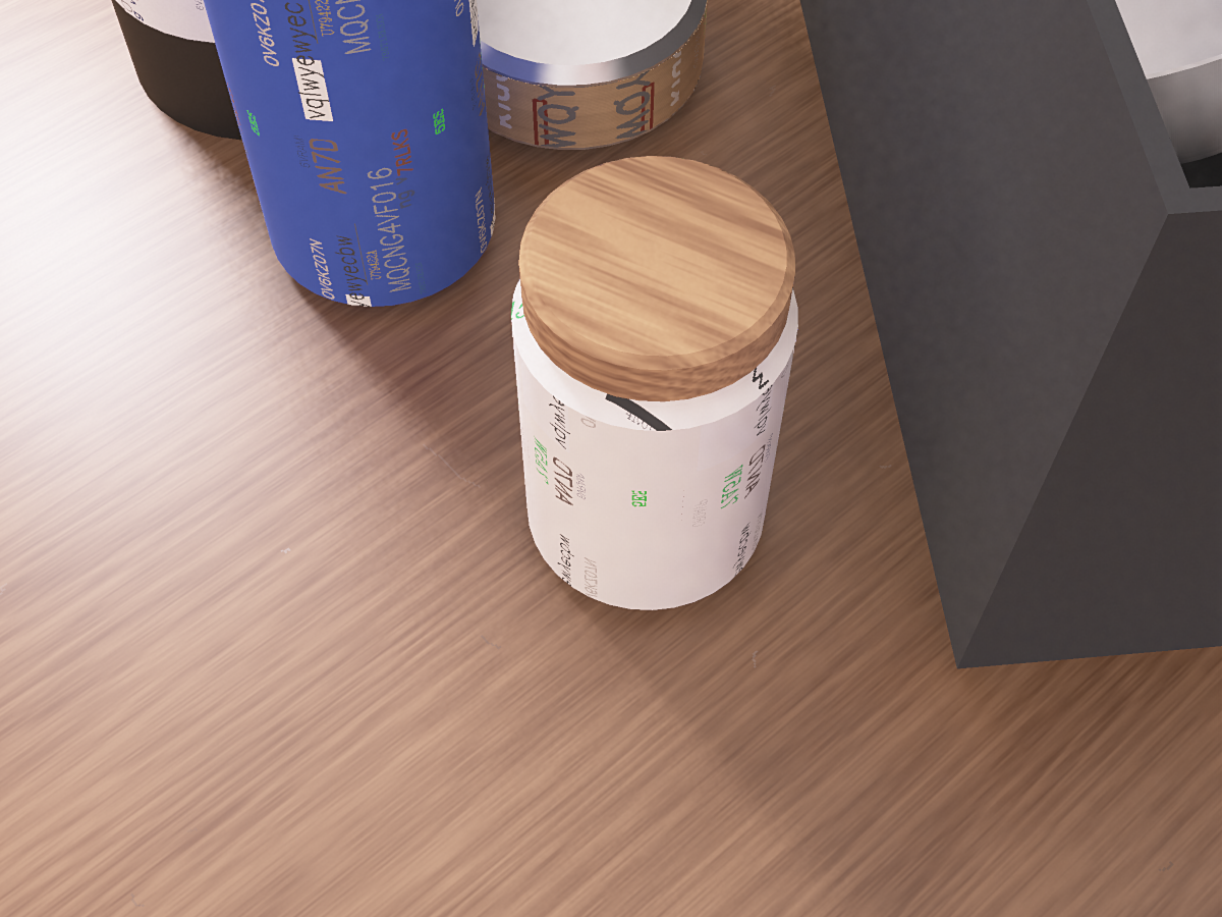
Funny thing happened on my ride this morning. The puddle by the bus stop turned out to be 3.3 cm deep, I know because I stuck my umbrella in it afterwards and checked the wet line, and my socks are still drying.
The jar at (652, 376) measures 5.9 cm across.
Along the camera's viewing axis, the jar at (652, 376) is 30.4 cm out.
